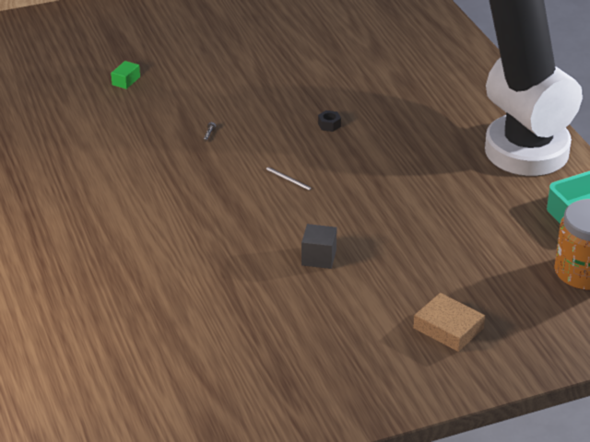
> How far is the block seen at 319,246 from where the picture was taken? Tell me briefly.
In camera coordinates, the block seen at 319,246 has a depth of 2.03 metres.
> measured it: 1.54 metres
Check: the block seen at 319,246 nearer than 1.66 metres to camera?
yep
